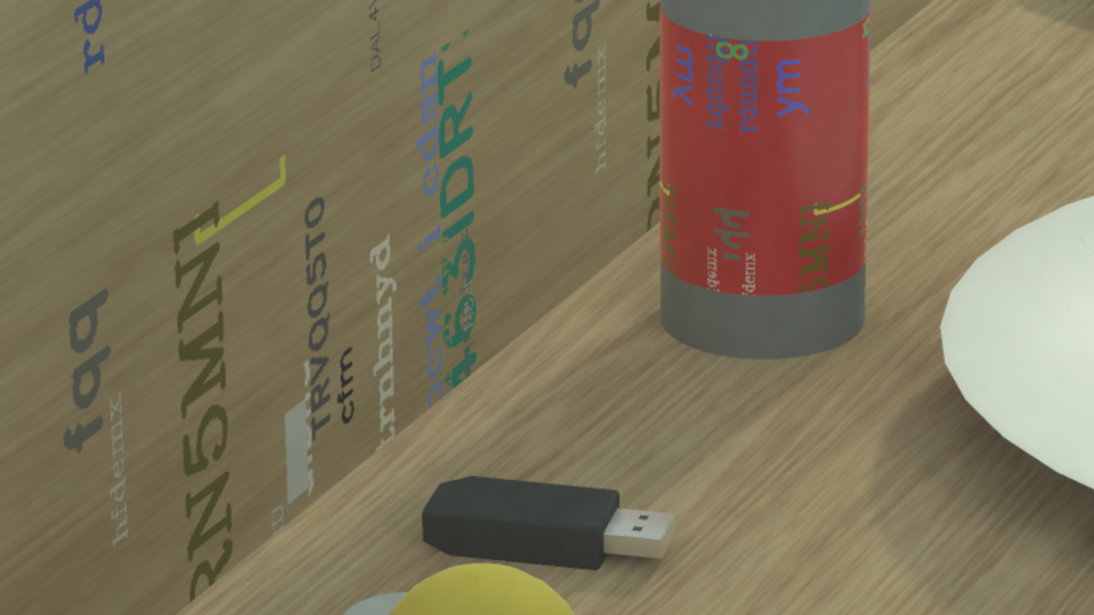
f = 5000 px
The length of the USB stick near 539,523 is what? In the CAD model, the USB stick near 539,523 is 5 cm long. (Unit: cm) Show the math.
True span = 5.0 cm (as stated)
No estimate is needed, so the answer is 5.0 cm.
